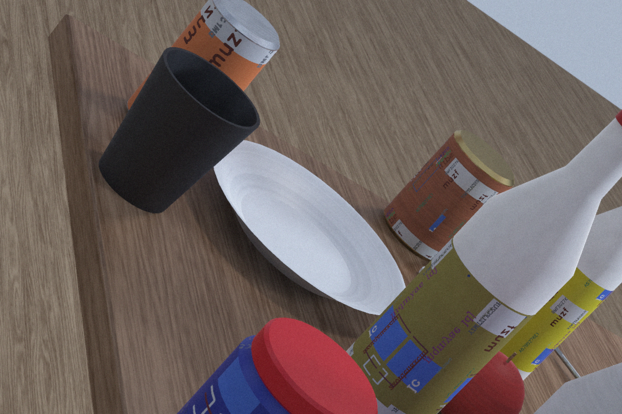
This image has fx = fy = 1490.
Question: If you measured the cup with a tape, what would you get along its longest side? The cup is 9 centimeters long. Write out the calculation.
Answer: Actual size = 9.0 cm, as given
No estimate is needed, so the answer is 9.0 cm.
